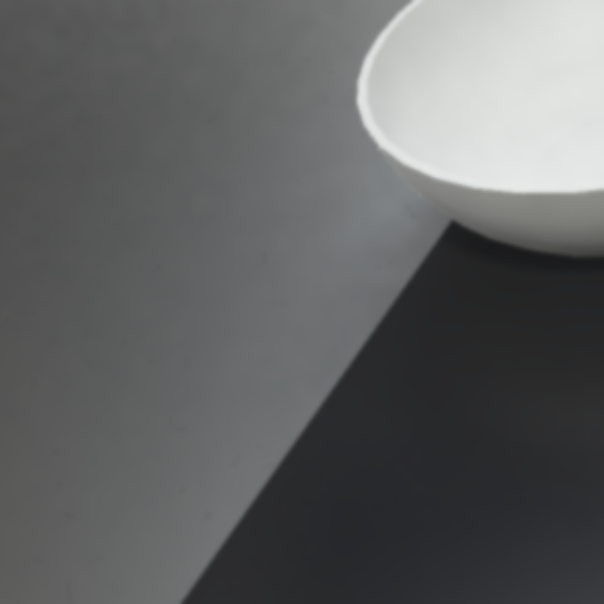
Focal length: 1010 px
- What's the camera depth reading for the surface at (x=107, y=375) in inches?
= 14.1
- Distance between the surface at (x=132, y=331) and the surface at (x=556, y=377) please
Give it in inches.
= 6.3
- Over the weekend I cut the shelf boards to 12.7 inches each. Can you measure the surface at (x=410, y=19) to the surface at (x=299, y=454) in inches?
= 6.3
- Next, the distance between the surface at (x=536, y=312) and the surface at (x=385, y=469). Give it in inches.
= 2.8
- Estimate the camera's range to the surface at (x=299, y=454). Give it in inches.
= 11.7
